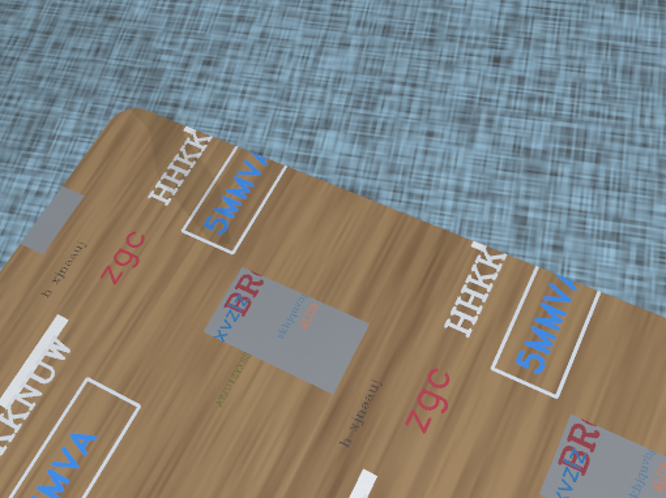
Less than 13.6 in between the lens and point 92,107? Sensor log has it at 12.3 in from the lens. Yes.
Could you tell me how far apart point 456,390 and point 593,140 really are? 4.6 in.
